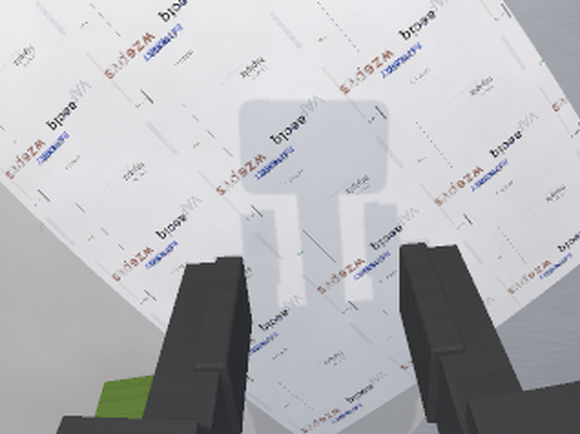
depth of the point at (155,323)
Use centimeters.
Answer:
27.9
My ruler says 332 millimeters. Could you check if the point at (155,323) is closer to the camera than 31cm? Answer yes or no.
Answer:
No
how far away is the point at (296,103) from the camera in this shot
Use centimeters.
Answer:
27.8
